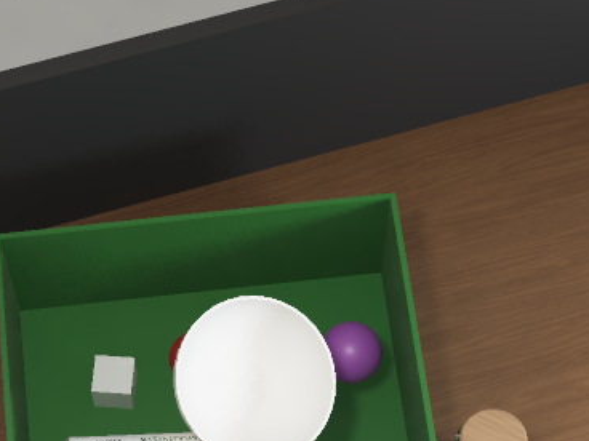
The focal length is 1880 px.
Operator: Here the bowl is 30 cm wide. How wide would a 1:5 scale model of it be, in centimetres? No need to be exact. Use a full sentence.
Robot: Going by the figure you gave, it's 6 cm.
